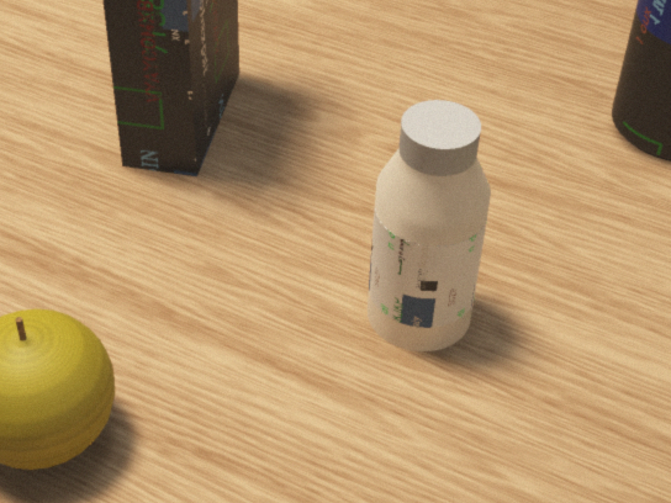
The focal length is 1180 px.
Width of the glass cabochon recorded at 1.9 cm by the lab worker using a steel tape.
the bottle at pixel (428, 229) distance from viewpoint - 45 cm
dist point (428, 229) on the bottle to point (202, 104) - 16.3 cm
